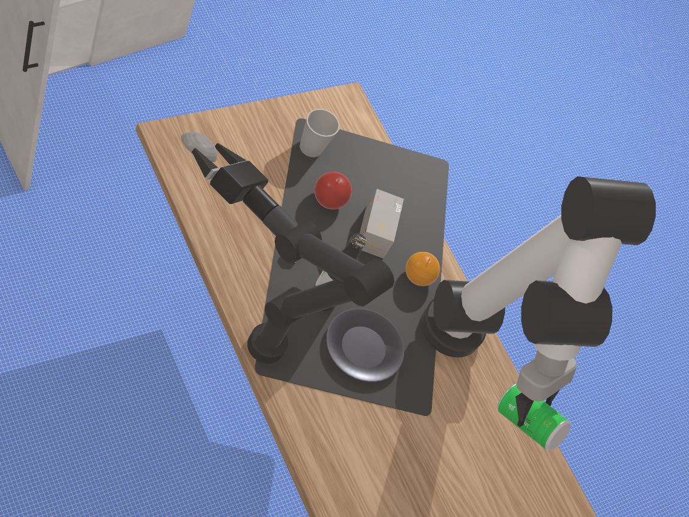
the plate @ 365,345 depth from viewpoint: 7.9ft
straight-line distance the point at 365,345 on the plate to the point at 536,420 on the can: 1.5ft
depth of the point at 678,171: 12.9ft
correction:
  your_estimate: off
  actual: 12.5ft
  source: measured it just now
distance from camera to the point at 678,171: 12.5ft
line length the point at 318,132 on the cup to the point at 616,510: 4.3ft
